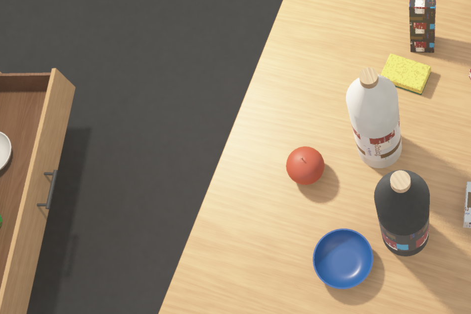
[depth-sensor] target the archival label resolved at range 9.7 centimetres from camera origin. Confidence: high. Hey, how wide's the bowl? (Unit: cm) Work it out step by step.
Distance ≈ 128.4 cm
Edges: (312, 258), (372, 258)
Apparent span = 372 - 312 = 60 px
Focal length ≈ 690 px
Real span = distance × apparent span / focal length = 128.4 × 60 / 690 = 11.2 cm
